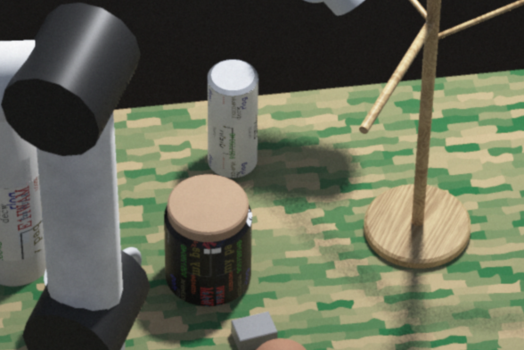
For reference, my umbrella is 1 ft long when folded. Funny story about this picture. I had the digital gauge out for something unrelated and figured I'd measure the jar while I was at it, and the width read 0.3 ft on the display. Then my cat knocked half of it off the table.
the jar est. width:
0.3 ft
